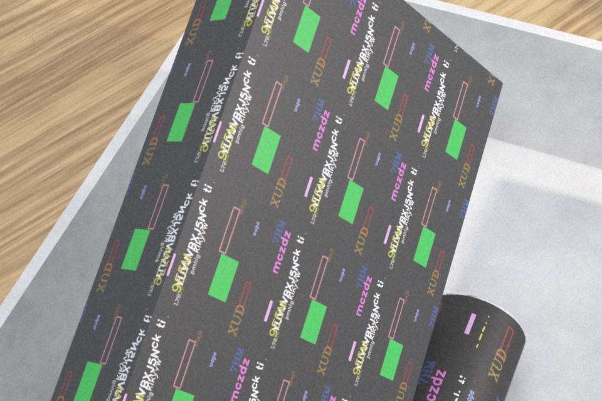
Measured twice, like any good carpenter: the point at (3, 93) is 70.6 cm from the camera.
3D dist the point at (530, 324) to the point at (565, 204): 7.9 cm
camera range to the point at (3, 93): 70.6 cm
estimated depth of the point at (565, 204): 63 cm
